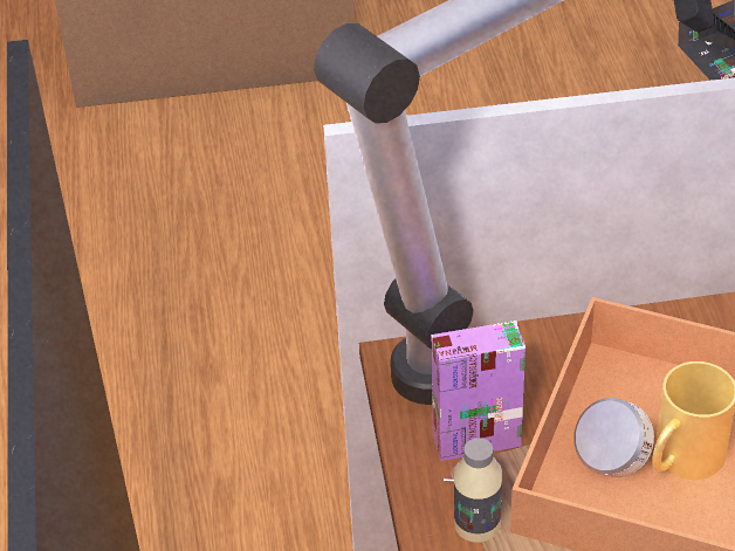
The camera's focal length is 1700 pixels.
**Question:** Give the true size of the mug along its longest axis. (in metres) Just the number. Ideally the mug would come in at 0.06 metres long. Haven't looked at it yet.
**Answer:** 0.13

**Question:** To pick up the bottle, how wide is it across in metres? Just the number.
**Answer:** 0.05

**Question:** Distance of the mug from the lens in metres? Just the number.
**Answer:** 1.83

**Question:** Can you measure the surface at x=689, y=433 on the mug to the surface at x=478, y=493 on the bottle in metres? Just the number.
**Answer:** 0.24

